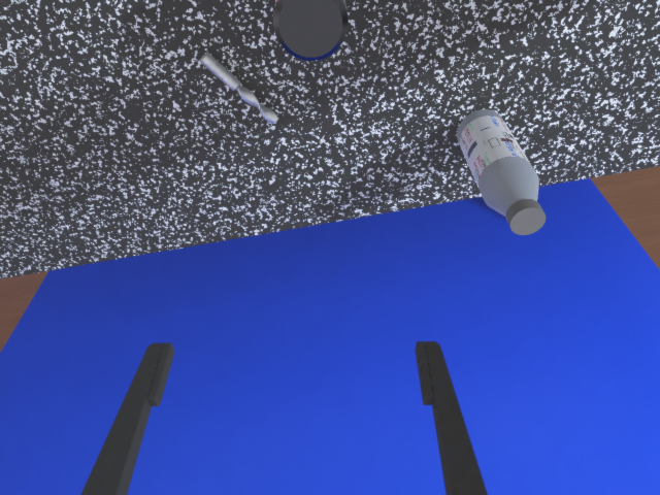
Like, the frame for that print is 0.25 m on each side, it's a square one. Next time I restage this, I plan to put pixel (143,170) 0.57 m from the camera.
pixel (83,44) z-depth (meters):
0.485
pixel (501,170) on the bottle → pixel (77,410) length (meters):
0.723
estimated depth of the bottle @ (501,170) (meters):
0.453
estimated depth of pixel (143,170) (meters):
0.579
